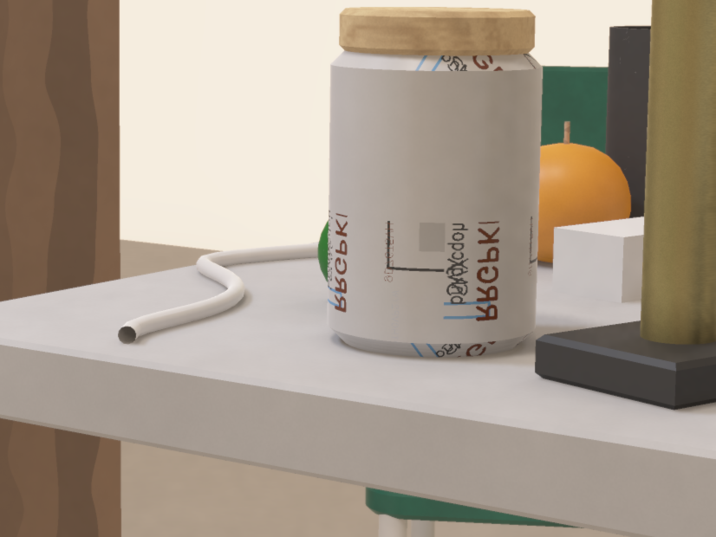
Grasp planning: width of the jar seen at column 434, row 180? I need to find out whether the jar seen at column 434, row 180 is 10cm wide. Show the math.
Distance from the camera ~ 71.7 cm
Edge pixels: (329, 179), (538, 184)
Size in the image = sqrt((538 - 329)**2 + (184 - 179)**2) = 209 px
Focal length ~ 2020 px
Physical size = distance from the camera * size in the image / focal length = 71.7 * 209 / 2020 = 7.4 cm
